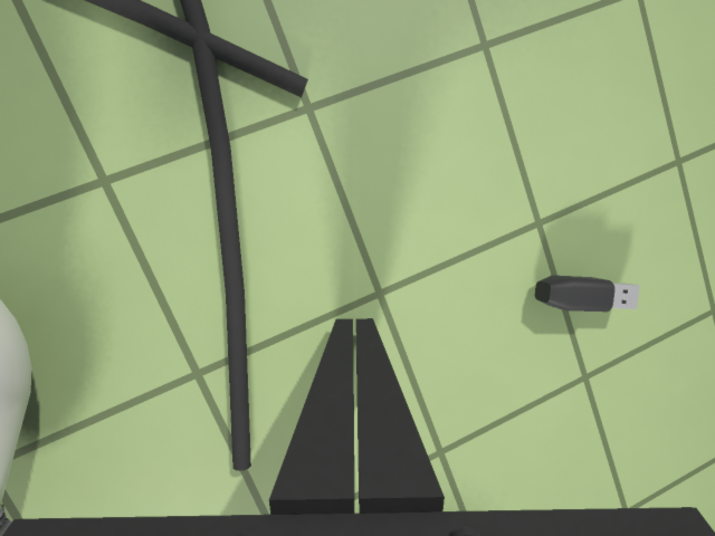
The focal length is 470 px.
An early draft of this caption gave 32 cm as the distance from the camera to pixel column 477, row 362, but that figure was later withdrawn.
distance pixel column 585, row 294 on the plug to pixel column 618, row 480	8.1 cm
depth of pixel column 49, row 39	11.7 cm
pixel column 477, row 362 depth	15.5 cm
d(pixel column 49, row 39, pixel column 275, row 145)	6.1 cm
